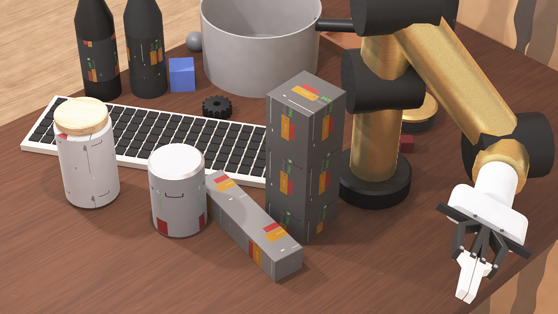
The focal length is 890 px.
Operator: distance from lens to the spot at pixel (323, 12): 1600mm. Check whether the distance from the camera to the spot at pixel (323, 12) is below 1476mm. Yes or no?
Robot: no
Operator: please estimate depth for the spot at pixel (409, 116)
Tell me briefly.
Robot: 1307mm from the camera.
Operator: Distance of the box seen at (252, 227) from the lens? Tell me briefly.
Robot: 1118mm.
